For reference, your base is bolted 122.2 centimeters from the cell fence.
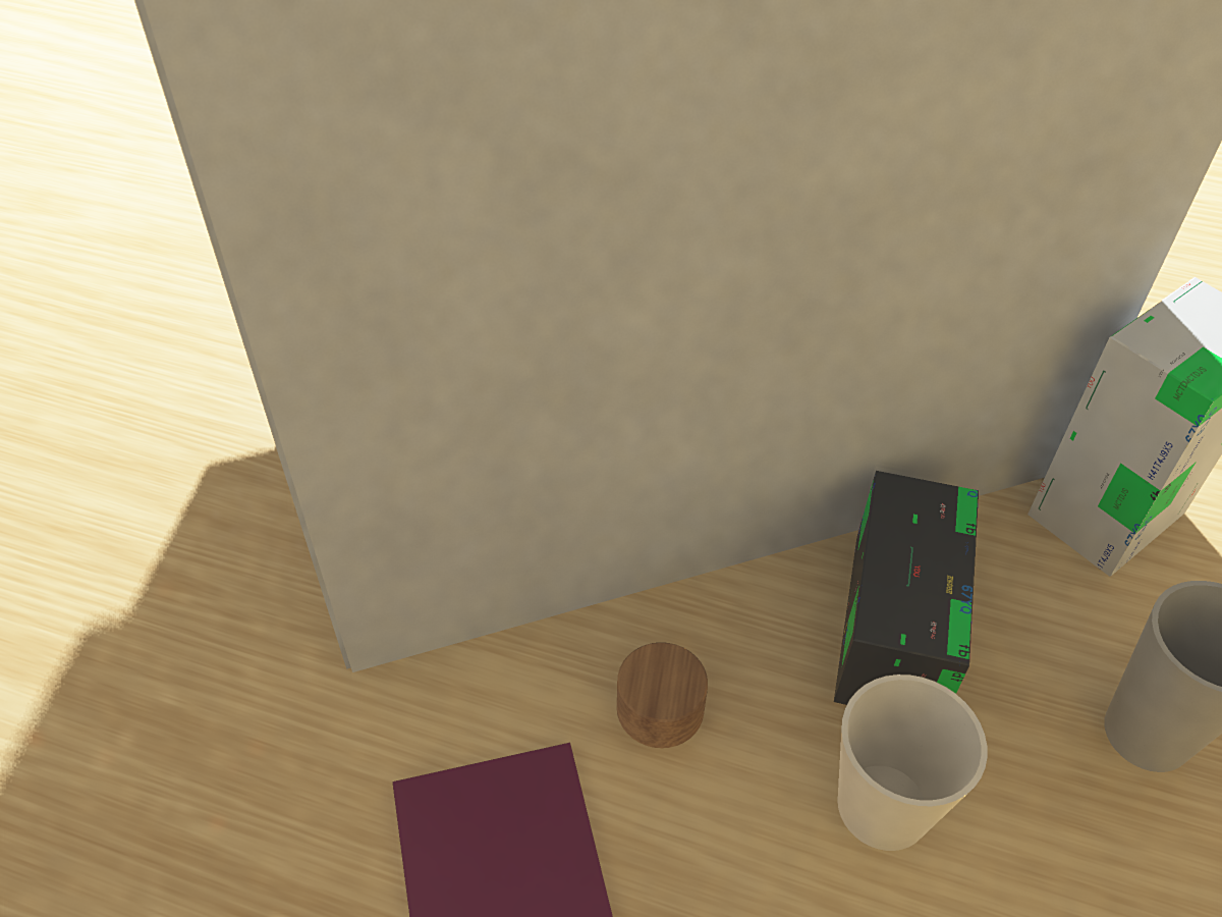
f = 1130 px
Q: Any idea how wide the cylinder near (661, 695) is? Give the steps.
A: Distance ≈ 63.2 cm
Endpoints: (618, 693), (706, 696)
Span in the image = √((706 − 618)² + (696 − 693)²) = 88 px
Physical span = distance × span in the image ÷ focal length = 63.2 × 88 ÷ 1130 = 4.9 cm
